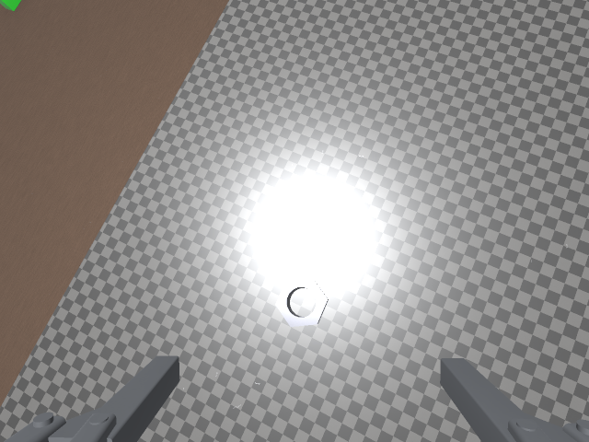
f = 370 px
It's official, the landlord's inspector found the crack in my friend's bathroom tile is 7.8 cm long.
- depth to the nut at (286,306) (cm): 25.9
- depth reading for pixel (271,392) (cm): 26.3
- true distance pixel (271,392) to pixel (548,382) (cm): 18.5
